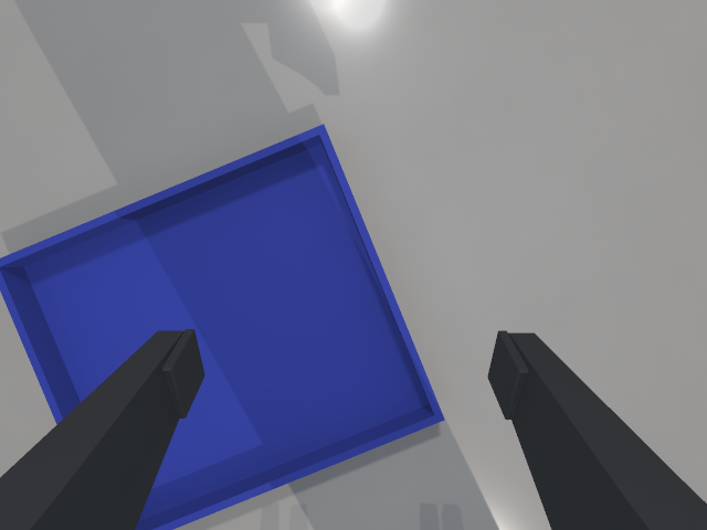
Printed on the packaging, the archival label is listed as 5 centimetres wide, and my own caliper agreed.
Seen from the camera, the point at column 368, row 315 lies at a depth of 23 centimetres.
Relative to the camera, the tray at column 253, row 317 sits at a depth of 23 centimetres.
